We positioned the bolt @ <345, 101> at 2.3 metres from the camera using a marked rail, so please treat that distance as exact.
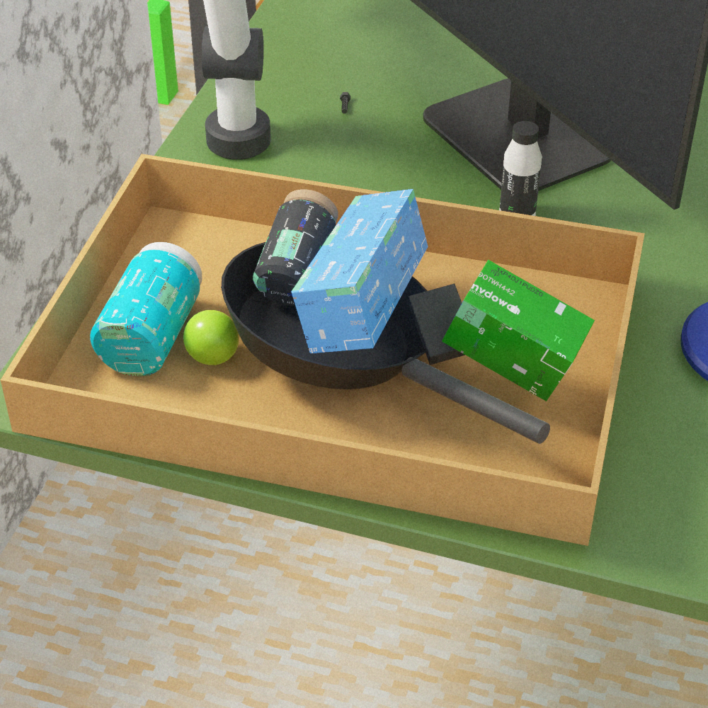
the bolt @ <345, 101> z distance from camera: 2.3 metres
